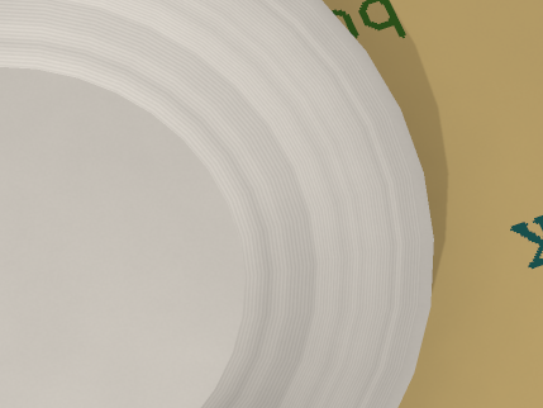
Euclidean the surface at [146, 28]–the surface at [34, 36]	3 cm
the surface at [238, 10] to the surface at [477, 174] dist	7 cm
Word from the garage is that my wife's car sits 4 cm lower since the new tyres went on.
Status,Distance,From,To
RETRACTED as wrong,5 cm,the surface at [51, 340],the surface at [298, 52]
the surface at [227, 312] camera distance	150 cm
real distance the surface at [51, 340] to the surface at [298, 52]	10 cm
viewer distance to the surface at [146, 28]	153 cm
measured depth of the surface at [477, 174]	152 cm
